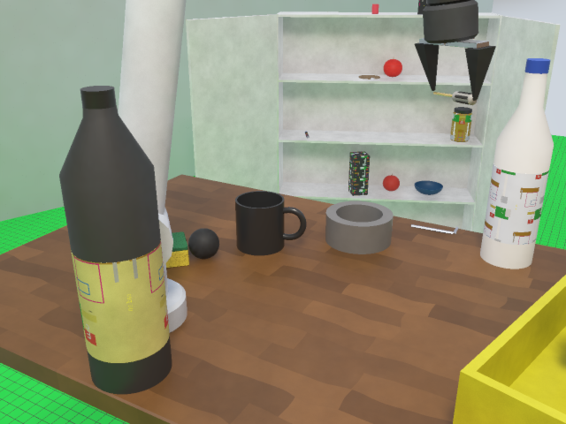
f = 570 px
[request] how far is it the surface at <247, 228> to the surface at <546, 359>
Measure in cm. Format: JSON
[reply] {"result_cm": 44.9}
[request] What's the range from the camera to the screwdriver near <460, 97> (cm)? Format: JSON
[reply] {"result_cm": 69.5}
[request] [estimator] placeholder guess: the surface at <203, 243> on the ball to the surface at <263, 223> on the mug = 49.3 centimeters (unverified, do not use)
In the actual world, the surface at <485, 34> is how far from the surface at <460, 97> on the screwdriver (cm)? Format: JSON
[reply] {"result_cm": 194.6}
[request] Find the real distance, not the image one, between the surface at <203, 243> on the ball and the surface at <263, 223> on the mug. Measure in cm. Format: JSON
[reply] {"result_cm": 9.6}
